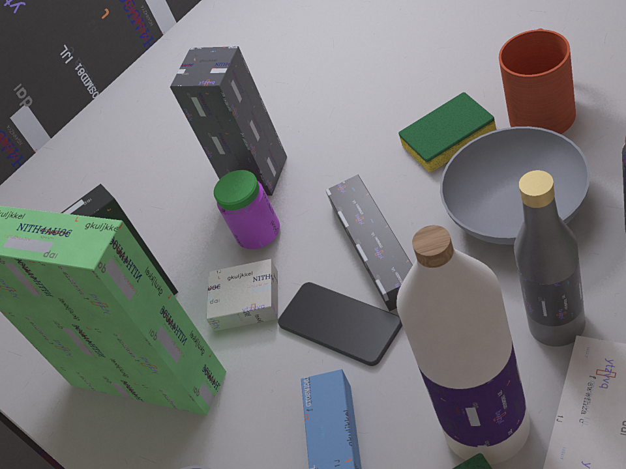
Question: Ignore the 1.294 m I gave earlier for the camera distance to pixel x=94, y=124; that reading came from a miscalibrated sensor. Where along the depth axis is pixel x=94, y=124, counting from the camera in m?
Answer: Approx. 1.444 m.

